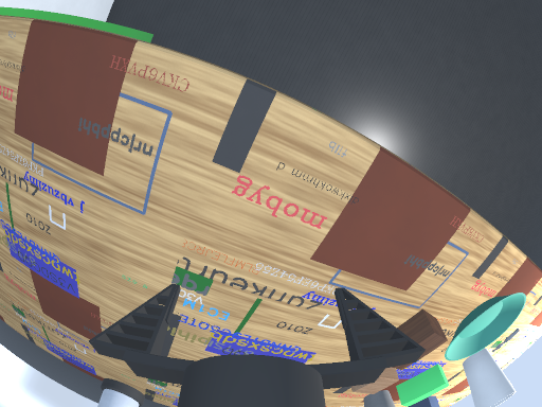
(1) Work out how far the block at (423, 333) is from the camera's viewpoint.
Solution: around 21.1 cm
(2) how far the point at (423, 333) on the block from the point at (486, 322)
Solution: around 16.8 cm
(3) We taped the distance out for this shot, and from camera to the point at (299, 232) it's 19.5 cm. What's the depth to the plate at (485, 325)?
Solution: around 28 cm
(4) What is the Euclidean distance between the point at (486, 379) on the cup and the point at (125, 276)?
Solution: around 58.6 cm
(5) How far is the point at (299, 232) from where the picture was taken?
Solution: 19.5 cm
